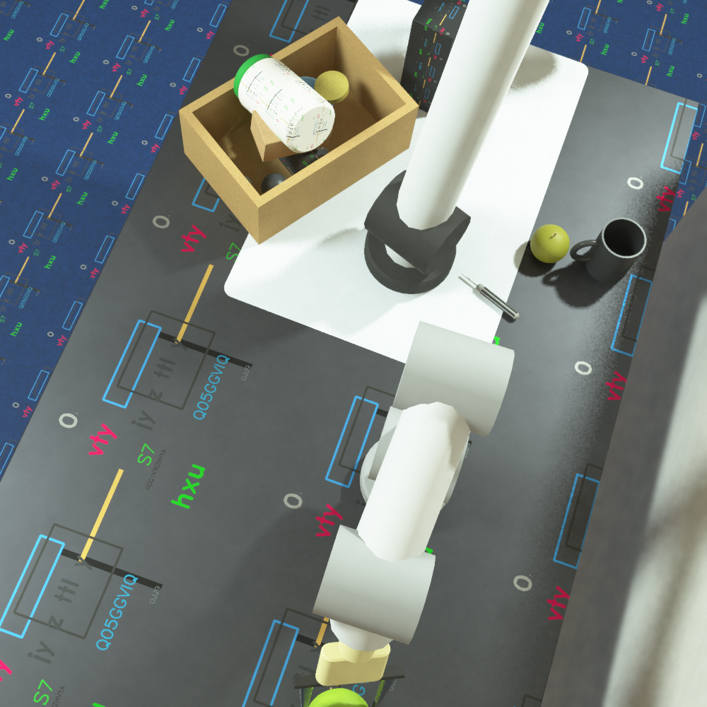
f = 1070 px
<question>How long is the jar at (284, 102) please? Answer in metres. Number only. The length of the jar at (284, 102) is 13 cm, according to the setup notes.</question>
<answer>0.13</answer>
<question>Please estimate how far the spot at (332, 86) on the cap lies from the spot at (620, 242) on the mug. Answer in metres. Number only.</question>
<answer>0.4</answer>
